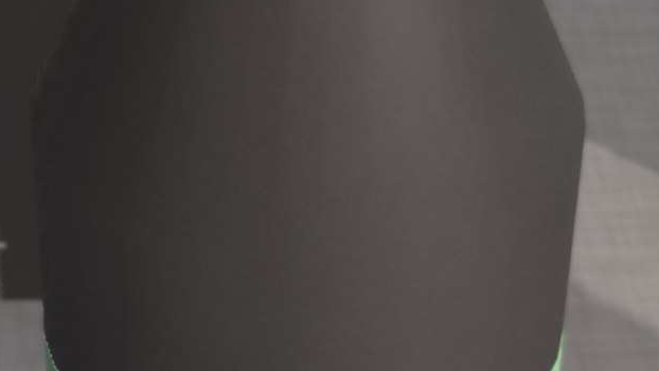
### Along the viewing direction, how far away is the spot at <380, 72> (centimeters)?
Around 27.5 cm.

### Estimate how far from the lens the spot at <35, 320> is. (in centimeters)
It's roughly 55.8 cm from the lens.

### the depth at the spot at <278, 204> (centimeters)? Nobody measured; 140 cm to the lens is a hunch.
The camera is 27.7 cm from the spot at <278, 204>.

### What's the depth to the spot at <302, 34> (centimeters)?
Close to 27.2 cm.

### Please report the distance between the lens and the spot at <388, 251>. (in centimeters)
Its depth is about 28 cm.

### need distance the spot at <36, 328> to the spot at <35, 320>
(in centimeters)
Roughly 0.3 cm in a straight line.

